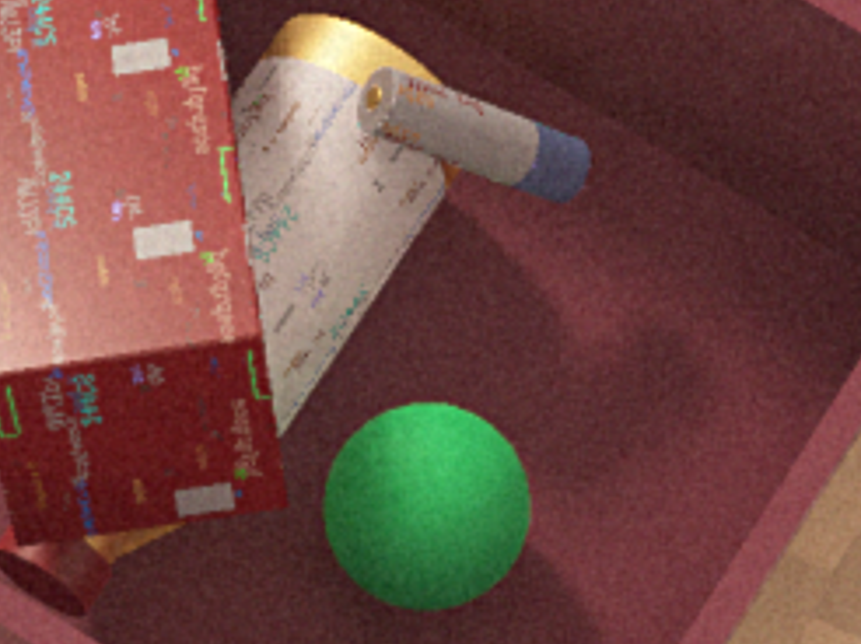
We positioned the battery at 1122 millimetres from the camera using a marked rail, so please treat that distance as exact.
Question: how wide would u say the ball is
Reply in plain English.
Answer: 57 millimetres

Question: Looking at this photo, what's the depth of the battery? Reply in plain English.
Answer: That's given as 1122 millimetres.

